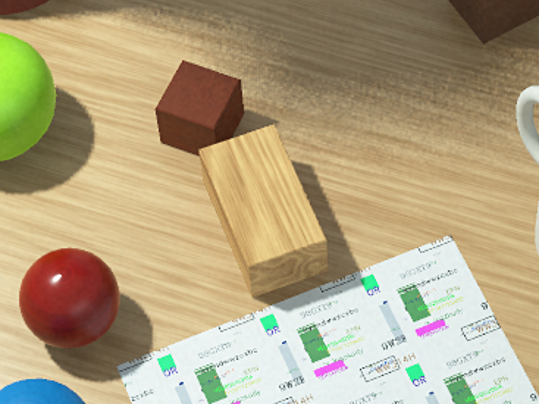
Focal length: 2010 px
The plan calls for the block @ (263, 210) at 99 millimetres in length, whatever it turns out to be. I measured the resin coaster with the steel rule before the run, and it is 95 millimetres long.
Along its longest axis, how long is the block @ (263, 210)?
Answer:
91 millimetres.
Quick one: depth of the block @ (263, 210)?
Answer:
1158 millimetres.
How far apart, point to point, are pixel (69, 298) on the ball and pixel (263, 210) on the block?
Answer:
124 millimetres.
